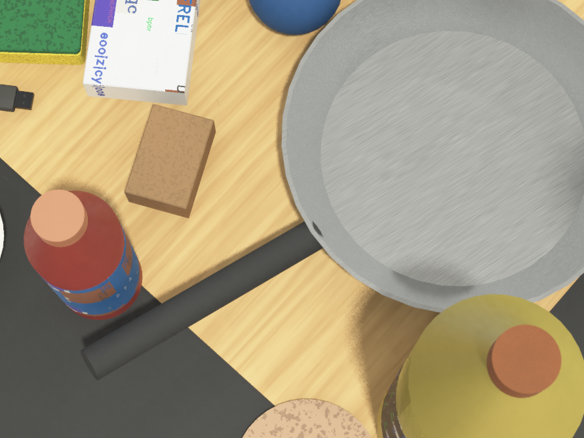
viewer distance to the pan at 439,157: 90 cm.
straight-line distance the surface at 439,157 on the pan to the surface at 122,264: 24 cm.
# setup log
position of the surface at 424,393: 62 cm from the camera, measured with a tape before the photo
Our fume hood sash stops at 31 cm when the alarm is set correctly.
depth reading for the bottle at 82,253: 74 cm.
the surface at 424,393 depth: 62 cm.
